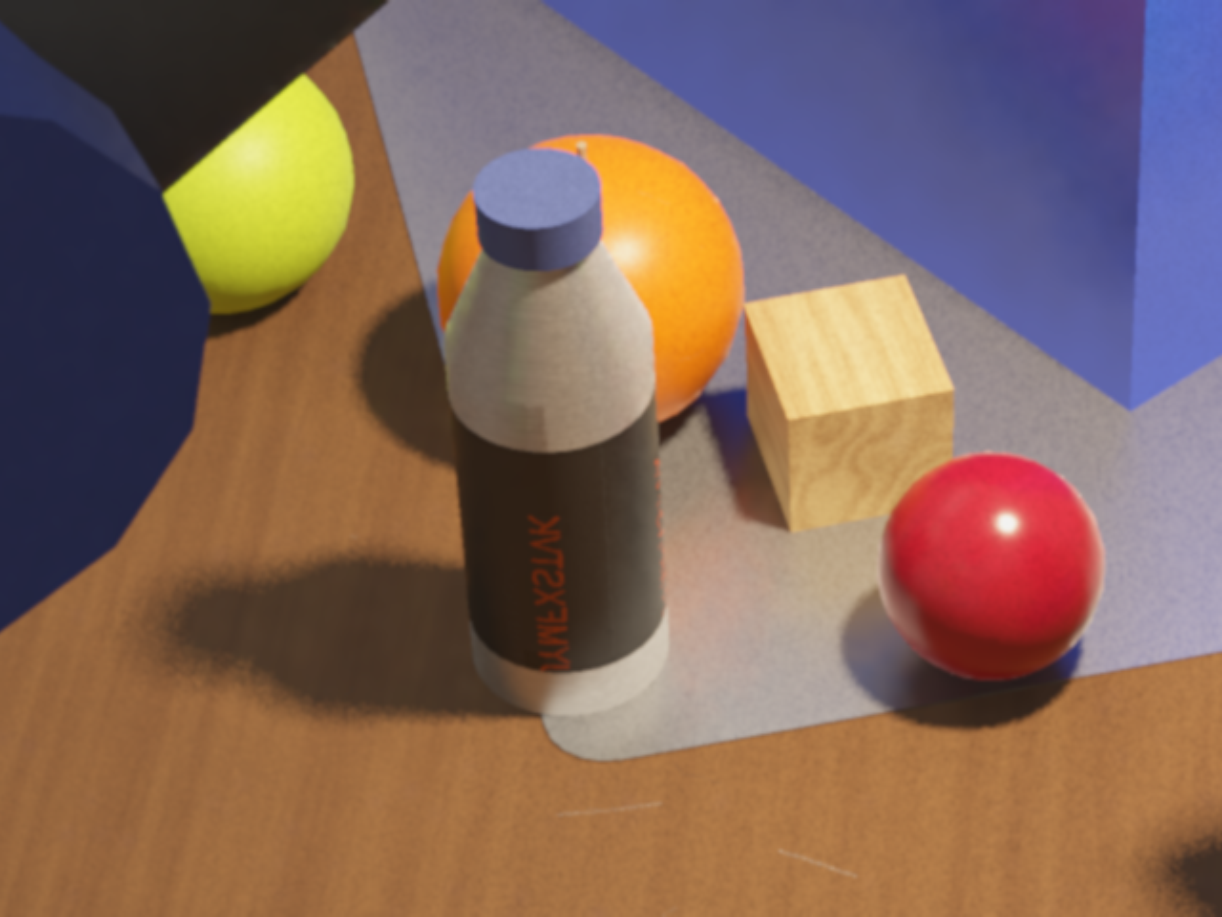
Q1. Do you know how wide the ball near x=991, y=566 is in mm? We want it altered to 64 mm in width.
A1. 55 mm

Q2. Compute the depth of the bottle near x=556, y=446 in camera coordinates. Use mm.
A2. 1078 mm

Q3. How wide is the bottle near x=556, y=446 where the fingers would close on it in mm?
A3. 49 mm

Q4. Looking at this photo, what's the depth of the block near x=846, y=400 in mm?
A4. 1164 mm

